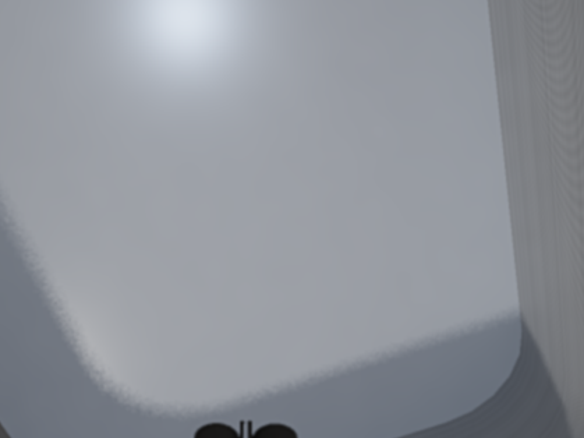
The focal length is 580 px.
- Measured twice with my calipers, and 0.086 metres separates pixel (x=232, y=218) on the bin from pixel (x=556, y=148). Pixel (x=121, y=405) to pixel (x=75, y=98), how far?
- 0.103 metres
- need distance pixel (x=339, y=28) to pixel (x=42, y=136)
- 0.082 metres
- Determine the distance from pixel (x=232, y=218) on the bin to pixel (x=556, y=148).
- 0.086 metres
